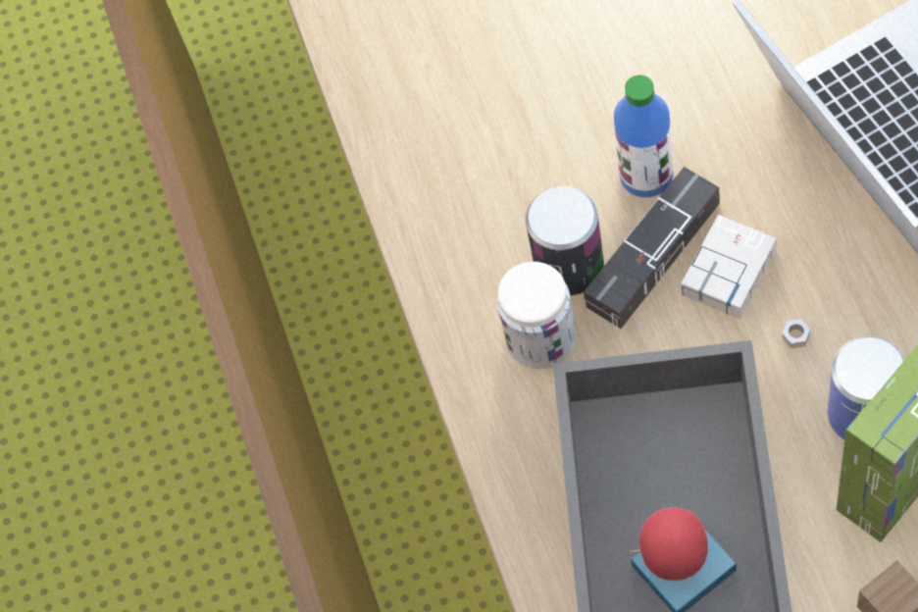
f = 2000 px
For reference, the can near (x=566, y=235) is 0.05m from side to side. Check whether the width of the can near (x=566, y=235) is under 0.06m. Yes.
